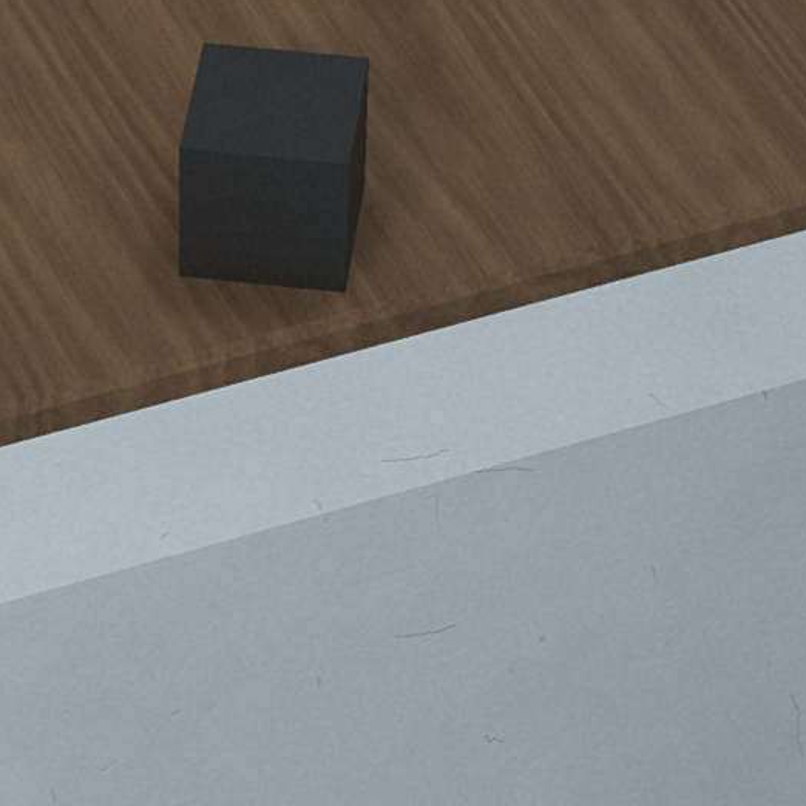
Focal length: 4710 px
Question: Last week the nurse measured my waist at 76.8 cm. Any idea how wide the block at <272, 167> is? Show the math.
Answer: Distance from the camera ≈ 80.9 cm
Edge pixels: (180, 158), (363, 175)
Size in pixels = √((363 − 180)² + (175 − 158)²) = 184 px
Physical size = distance from the camera × size in pixels / focal length = 80.9 × 184 / 4710 = 3.2 cm
